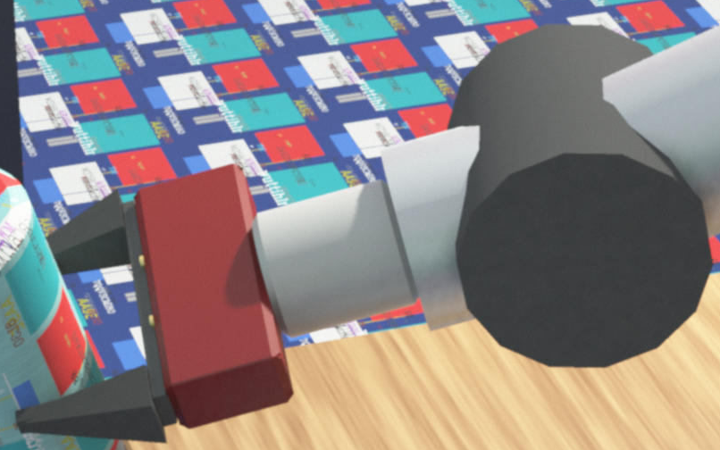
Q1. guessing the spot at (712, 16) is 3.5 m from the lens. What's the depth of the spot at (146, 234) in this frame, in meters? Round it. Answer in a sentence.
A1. Relative to the camera, the spot at (146, 234) sits at a depth of 1.22 m.

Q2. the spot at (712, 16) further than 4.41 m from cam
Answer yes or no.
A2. no

